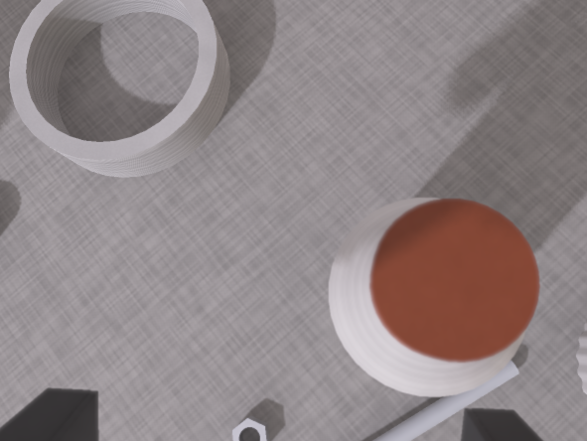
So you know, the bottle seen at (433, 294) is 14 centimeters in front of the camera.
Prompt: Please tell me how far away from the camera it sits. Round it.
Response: 14 centimeters

